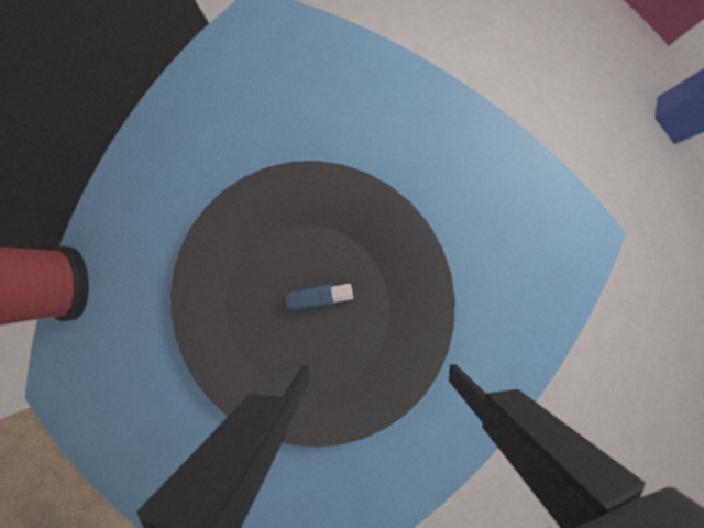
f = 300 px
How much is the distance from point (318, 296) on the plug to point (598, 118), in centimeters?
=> ~138.8 cm.
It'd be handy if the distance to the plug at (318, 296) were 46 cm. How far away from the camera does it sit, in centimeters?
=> ~23.1 cm.
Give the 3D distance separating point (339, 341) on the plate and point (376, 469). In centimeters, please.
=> ~13.5 cm.
